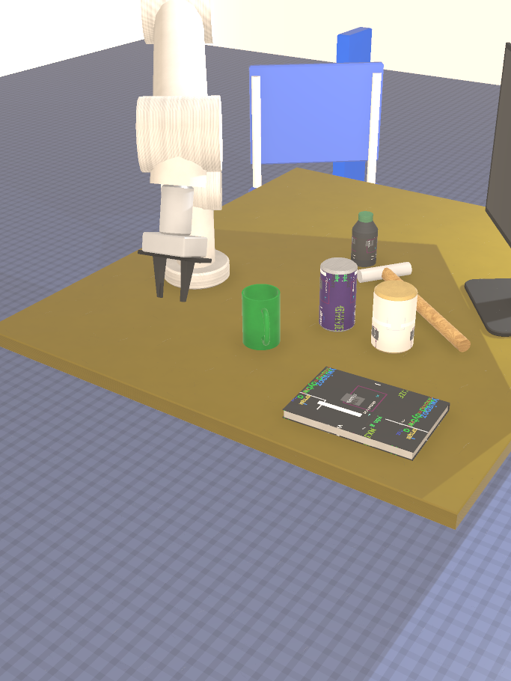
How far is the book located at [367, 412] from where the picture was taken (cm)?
135.6
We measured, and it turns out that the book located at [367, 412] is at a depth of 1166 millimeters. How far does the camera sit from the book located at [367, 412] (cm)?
116.6
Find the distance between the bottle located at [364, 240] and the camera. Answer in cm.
156.1
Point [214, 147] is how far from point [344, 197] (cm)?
90.2
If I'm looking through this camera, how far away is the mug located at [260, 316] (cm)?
130.7
